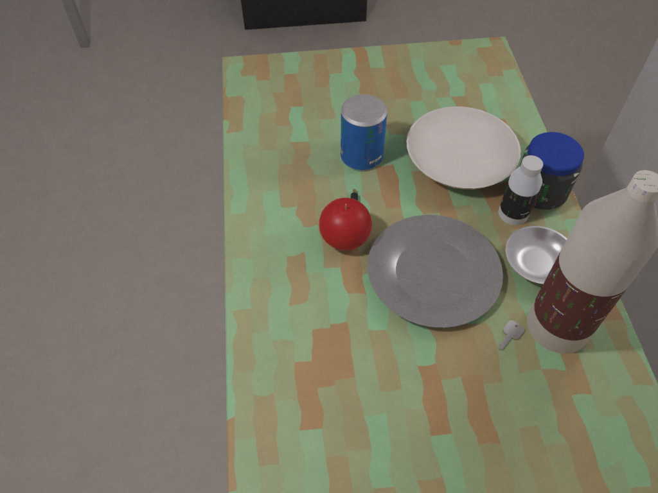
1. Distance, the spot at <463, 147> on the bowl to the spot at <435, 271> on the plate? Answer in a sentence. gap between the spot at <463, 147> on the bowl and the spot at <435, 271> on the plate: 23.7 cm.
The distance from the spot at <463, 147> on the bowl to the spot at <435, 271> on the plate is 23.7 cm.
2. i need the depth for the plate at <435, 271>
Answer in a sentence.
The camera sees the plate at <435, 271> at a depth of 82.7 cm.
